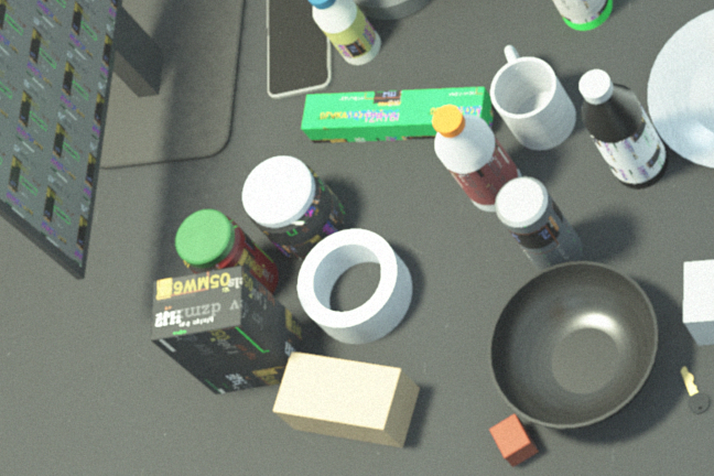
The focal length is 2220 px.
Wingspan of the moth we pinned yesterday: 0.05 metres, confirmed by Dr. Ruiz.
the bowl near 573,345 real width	0.17 metres.
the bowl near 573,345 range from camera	2.19 metres.
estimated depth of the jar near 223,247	2.22 metres.
